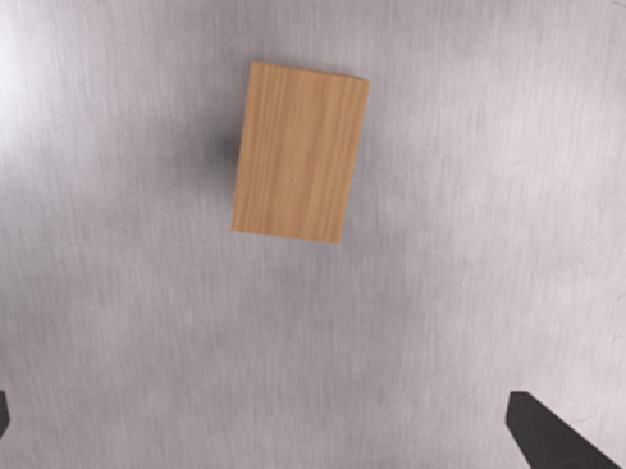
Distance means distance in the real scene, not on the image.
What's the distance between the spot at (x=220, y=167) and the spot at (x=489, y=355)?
150 mm
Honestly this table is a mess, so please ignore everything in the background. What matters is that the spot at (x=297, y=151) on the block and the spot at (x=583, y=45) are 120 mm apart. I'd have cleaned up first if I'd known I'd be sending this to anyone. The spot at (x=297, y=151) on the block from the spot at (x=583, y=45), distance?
120 mm
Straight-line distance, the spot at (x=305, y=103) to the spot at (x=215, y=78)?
40 mm
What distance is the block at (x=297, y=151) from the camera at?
211 mm
